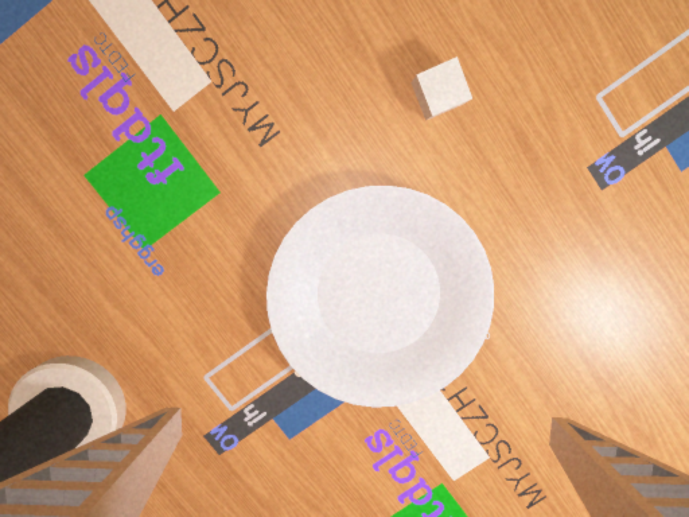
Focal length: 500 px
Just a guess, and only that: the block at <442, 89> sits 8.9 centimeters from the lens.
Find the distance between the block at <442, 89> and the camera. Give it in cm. about 35.4 centimetres
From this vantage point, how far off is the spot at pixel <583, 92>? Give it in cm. about 38.4 centimetres
